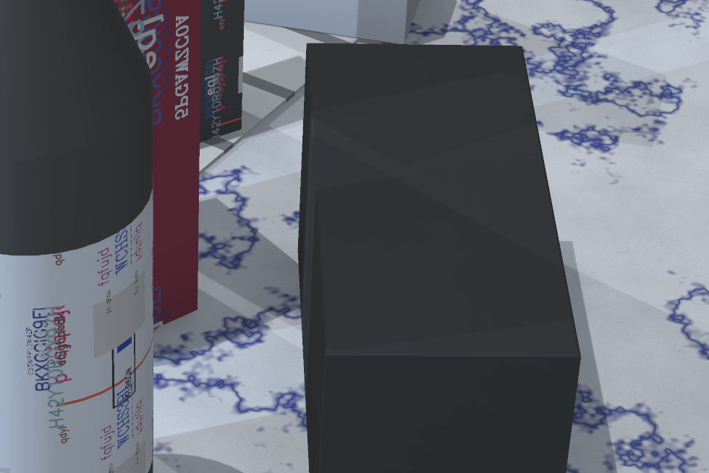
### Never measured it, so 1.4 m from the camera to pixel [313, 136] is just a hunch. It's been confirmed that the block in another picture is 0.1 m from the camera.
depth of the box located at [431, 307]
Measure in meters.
Estimated at 0.821 m.

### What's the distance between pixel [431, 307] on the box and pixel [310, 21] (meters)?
0.334 m or so.

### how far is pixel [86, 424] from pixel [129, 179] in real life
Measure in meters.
The distance is about 0.088 m.

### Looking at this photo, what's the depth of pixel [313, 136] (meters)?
0.897 m.

